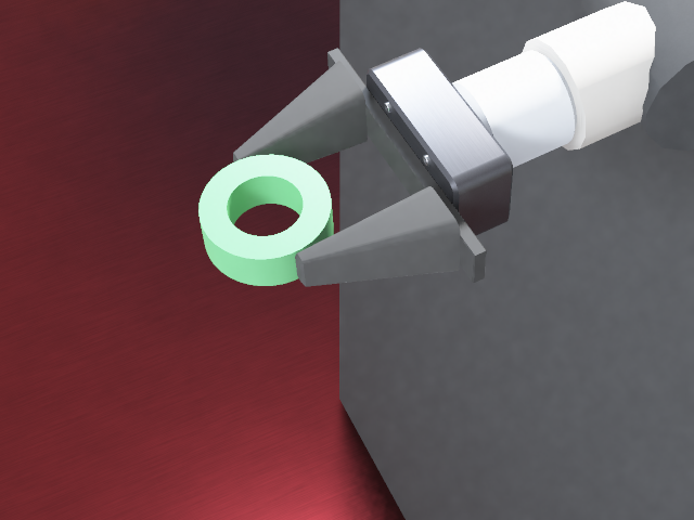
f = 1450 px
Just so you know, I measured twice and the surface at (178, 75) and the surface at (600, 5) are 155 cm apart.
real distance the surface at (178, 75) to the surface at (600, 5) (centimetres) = 155
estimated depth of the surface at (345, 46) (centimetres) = 131
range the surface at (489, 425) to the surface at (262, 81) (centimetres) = 97
